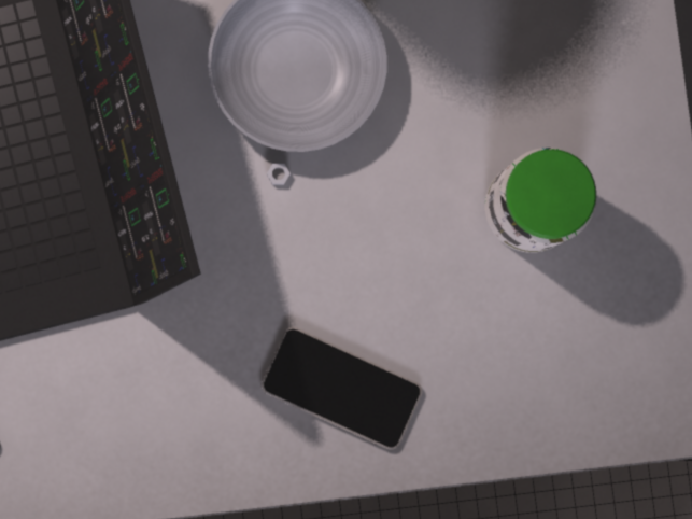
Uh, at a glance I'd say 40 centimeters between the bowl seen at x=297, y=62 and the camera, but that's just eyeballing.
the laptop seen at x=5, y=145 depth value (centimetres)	209
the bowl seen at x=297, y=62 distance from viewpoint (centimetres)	213
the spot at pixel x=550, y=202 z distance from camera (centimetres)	201
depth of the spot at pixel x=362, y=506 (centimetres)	304
